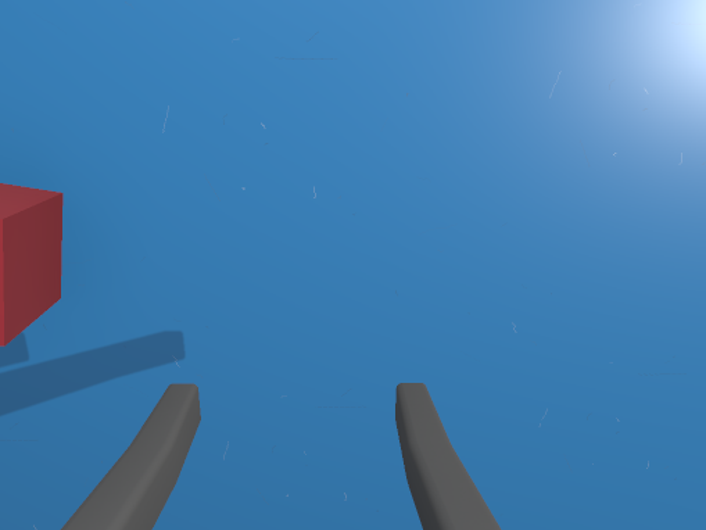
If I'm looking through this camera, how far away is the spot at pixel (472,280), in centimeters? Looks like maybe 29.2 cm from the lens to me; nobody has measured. 25.7 cm
